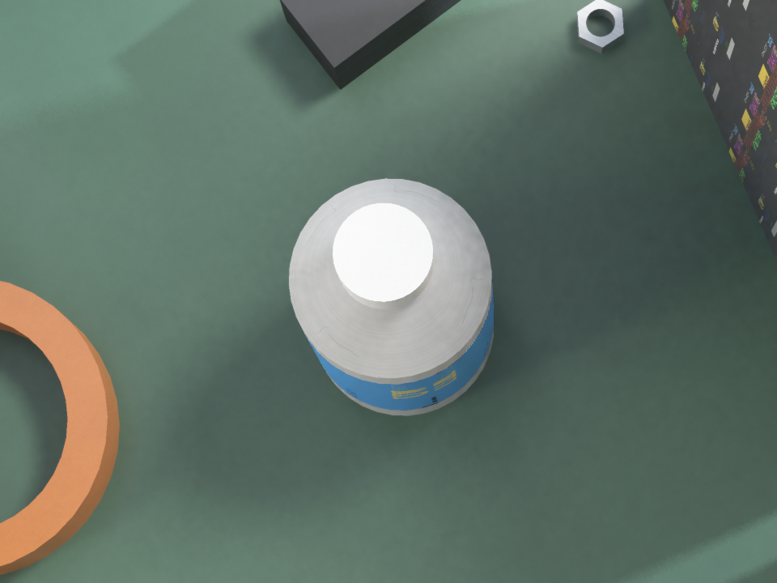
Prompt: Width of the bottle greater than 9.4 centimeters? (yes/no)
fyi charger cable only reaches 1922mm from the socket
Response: no

